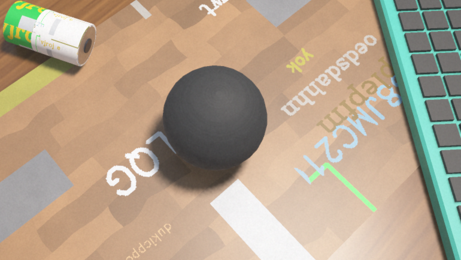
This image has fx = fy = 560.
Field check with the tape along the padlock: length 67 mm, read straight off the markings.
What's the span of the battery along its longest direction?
67 mm.
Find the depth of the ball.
335 mm.
